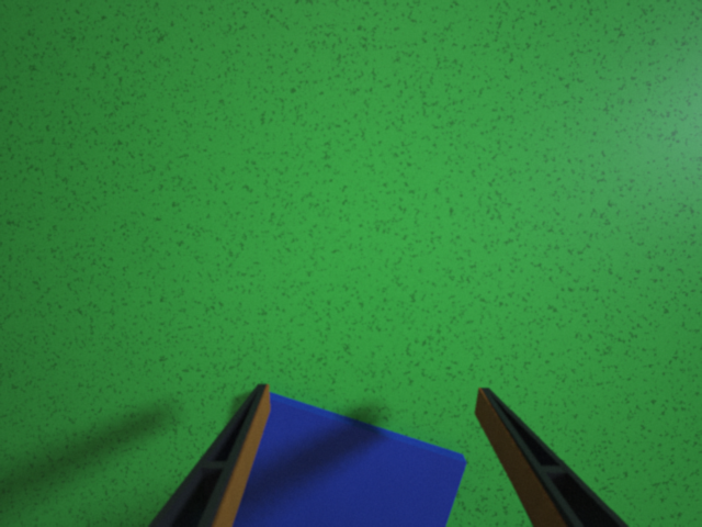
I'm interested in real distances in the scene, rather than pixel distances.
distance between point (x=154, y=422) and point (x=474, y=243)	14.6 centimeters.
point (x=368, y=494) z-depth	11.8 centimeters.
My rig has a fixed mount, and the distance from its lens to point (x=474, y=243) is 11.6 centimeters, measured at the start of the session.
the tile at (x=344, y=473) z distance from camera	11.8 centimeters.
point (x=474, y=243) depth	11.6 centimeters.
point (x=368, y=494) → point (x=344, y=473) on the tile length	1.2 centimeters.
